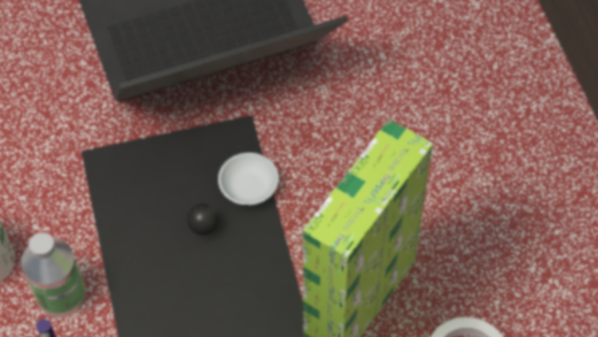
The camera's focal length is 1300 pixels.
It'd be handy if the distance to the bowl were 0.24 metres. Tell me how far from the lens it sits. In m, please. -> ~1.8 metres
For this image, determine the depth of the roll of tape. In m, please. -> ~1.68 metres
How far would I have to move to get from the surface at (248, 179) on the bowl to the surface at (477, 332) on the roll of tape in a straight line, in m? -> ~0.39 metres
